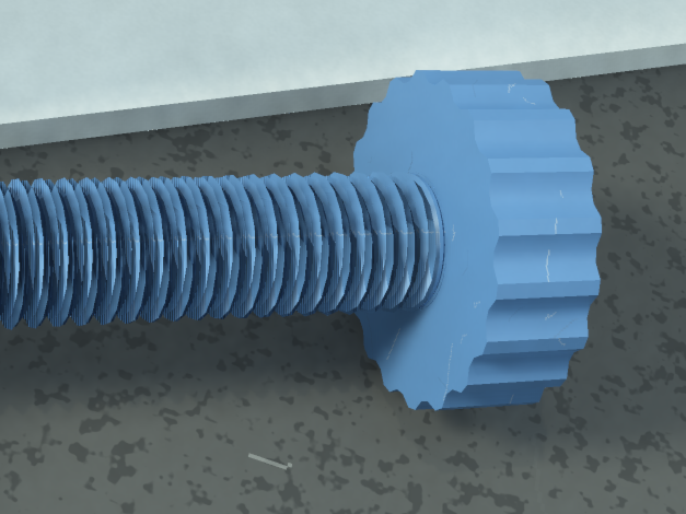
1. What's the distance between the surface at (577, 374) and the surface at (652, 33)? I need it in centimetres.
7.6 centimetres
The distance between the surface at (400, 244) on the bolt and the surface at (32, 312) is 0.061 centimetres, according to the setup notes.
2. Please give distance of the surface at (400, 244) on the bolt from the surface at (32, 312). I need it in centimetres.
It looks closer to 5.1 centimetres, so I'd double-check that 0.061 centimetres.
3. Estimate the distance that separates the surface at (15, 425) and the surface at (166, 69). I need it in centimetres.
6.8 centimetres
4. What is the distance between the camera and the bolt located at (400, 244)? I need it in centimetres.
25.3 centimetres
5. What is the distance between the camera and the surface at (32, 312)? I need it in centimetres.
23.5 centimetres
